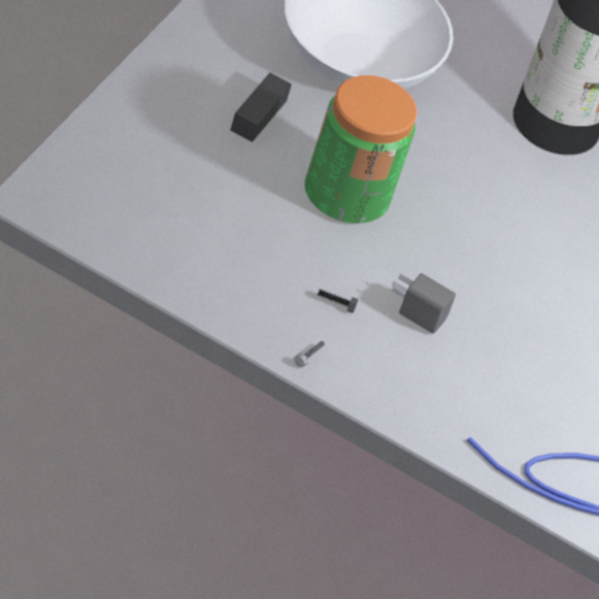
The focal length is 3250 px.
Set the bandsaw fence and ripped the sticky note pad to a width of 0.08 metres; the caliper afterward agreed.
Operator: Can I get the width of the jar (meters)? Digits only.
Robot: 0.08
